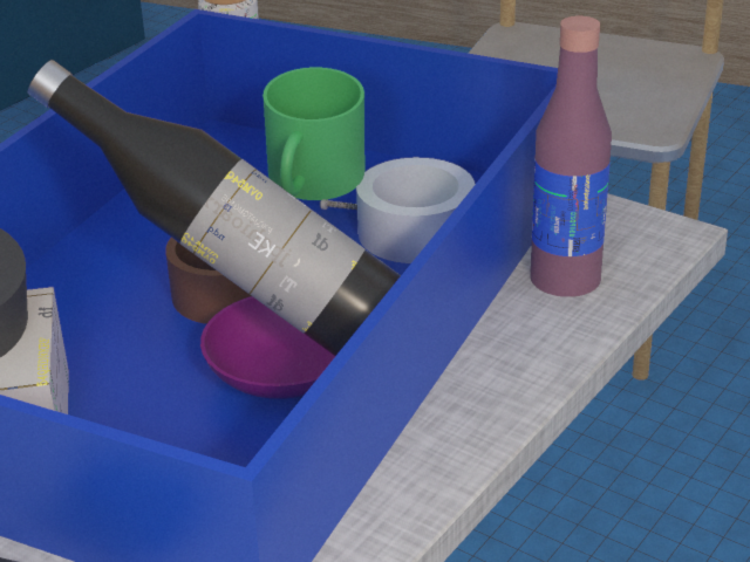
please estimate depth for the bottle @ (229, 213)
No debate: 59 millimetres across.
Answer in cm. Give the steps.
Real size: about 5.9 cm (as stated)
Edge pixels: (172, 238), (234, 154)
Size in the image = sqrt((234 - 172)^2 + (238 - 154)^2) = 104 px
Focal length: about 1390 px
Depth = focal length * real size / size in the image = 1390 * 5.9 / 104 = 78.9 cm
